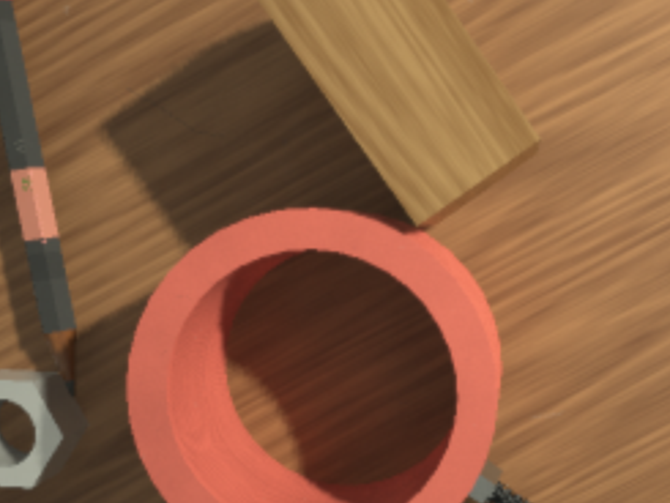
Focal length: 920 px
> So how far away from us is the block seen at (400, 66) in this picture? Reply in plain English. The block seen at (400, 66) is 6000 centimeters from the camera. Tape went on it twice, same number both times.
I think there's been a mix-up: it looks like 23.3 centimeters, not 6000 centimeters.
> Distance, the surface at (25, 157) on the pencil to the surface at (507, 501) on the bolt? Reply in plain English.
About 17.6 centimeters, straight-line.
